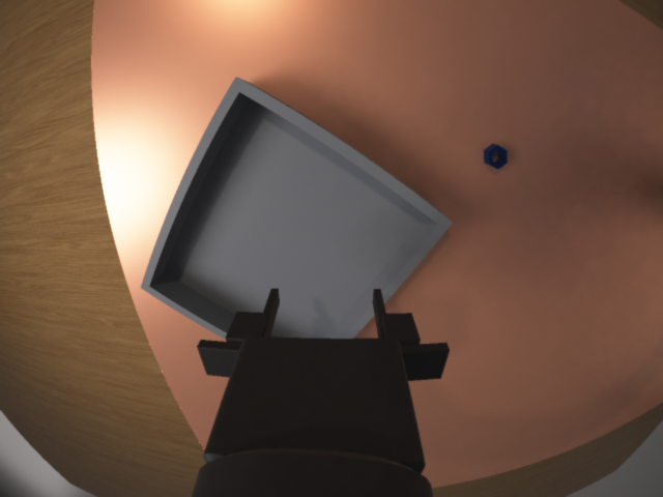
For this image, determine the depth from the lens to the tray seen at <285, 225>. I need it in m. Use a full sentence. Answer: In camera coordinates, the tray seen at <285, 225> has a depth of 0.222m.
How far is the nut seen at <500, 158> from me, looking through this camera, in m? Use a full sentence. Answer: The range from the camera to the nut seen at <500, 158> is 0.198m.
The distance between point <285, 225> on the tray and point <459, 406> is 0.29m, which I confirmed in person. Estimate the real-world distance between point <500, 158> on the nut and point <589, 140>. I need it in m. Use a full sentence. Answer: The 3D distance between point <500, 158> on the nut and point <589, 140> comes to 0.103m.
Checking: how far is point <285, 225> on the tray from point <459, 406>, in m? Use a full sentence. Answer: The direct distance between point <285, 225> on the tray and point <459, 406> works out to 0.29m.
